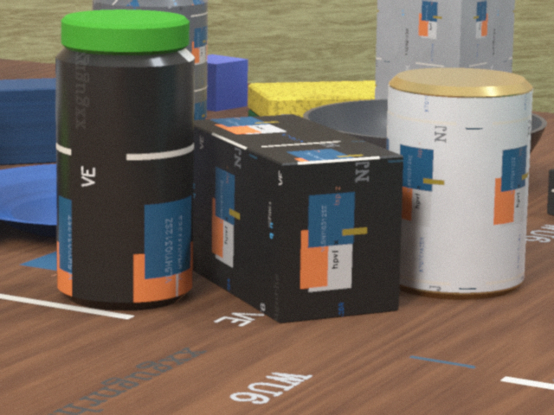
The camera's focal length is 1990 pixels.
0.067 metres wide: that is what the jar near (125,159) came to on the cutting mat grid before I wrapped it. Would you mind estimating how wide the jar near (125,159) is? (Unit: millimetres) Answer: 67 mm.
